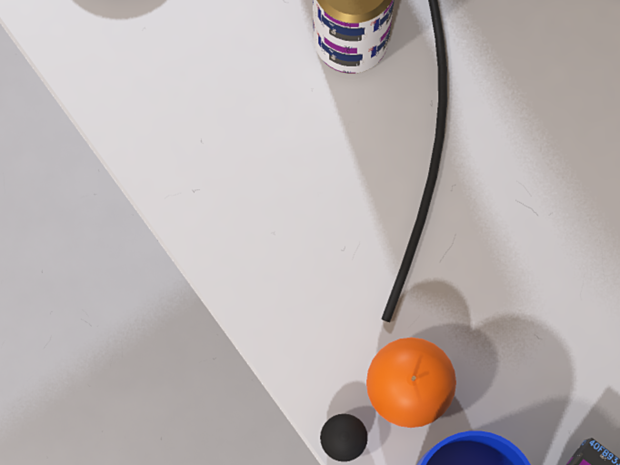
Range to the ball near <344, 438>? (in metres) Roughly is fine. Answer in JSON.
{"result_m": 1.16}
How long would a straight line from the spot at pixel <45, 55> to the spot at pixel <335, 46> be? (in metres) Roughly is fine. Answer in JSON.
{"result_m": 0.21}
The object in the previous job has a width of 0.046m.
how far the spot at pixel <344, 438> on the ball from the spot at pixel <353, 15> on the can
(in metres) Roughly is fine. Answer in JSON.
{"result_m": 0.28}
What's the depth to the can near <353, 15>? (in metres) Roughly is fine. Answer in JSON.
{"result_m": 1.1}
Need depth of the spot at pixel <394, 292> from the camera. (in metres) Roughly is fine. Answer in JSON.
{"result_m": 1.2}
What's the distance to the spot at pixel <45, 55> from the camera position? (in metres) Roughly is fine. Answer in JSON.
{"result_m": 1.24}
